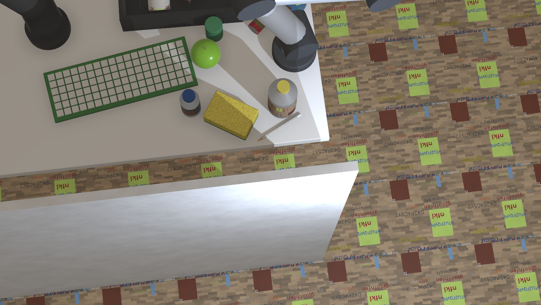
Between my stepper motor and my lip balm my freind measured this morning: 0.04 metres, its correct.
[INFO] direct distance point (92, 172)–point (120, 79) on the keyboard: 0.85 metres
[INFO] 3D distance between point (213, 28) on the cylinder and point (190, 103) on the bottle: 0.21 metres
